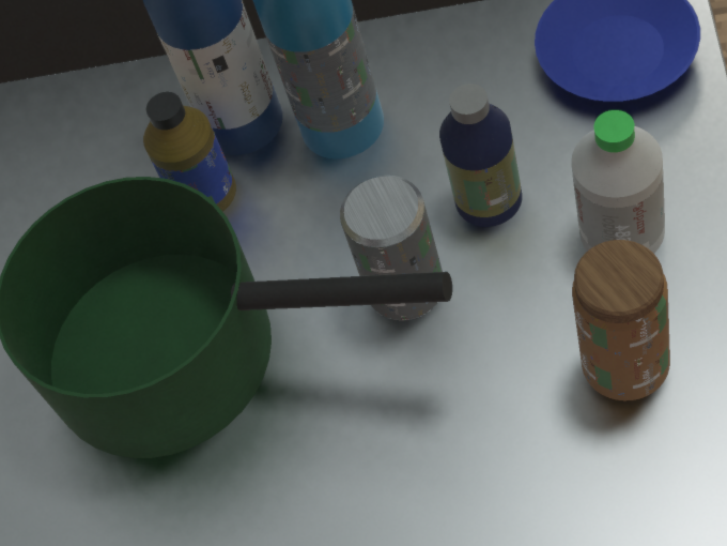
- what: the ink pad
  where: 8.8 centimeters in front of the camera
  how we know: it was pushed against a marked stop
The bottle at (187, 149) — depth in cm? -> About 127.4 centimeters from the camera.
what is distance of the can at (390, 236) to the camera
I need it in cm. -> That's 115.9 centimeters.
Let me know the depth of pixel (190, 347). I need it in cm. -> Around 128 centimeters.
